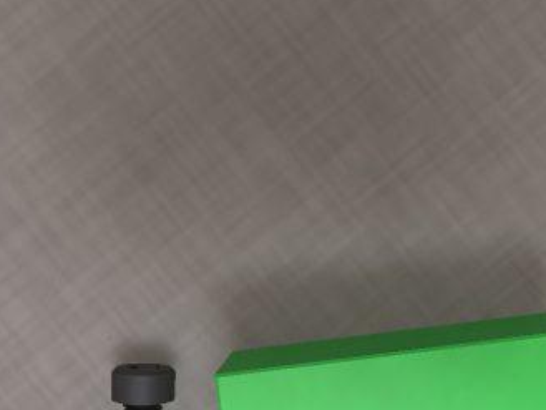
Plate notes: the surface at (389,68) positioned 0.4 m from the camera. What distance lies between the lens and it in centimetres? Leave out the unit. 40
